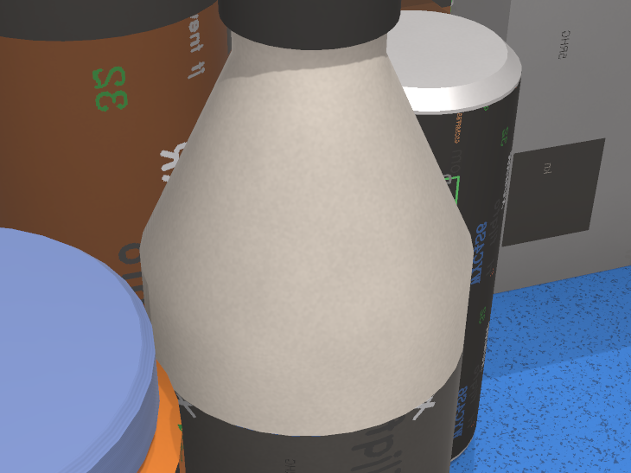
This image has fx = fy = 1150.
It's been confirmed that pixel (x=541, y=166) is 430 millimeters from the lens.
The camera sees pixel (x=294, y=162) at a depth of 200 millimeters.
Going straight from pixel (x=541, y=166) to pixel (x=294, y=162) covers 247 millimeters.
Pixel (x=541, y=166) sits 430 millimeters from the camera.
